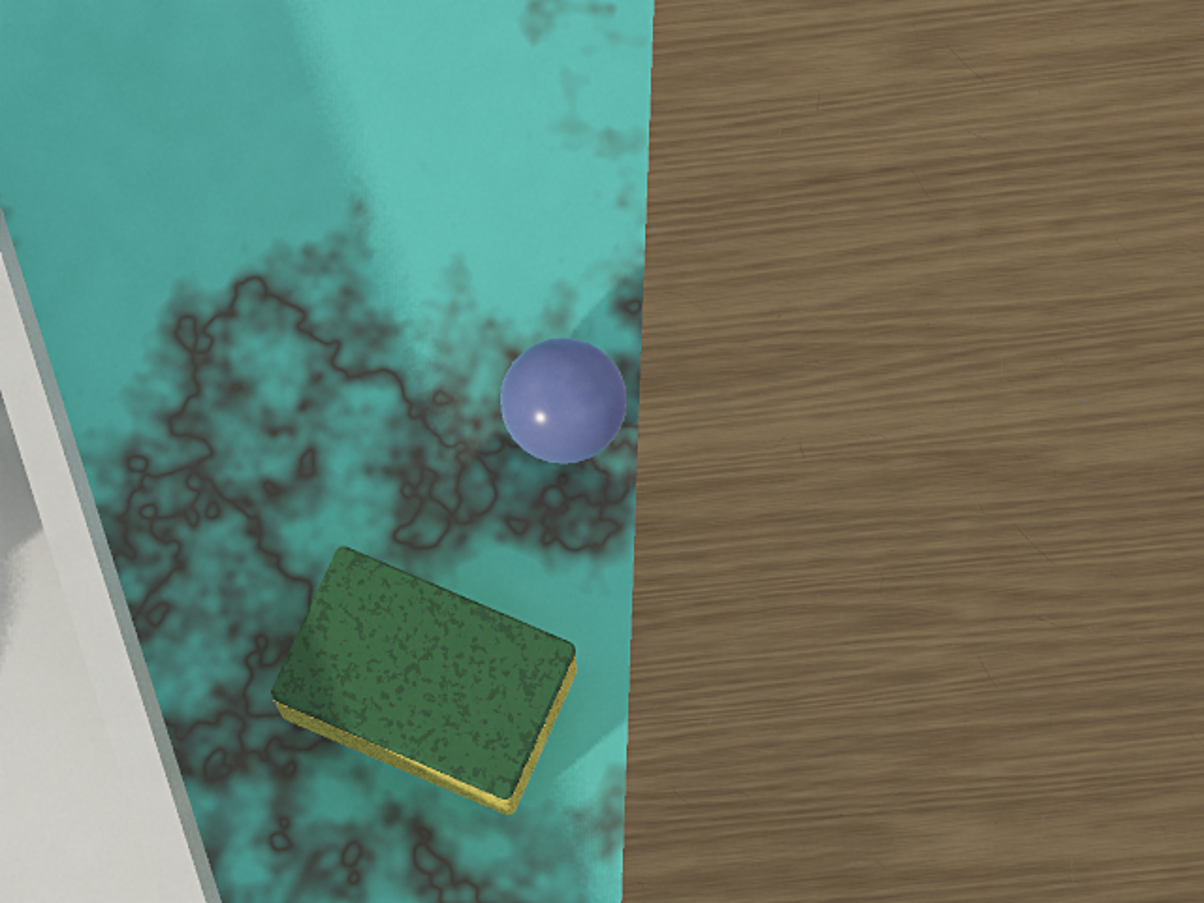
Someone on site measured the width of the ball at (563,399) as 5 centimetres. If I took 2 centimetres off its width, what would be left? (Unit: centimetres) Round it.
3 centimetres.
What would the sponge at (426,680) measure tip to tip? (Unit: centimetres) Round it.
About 11 centimetres.
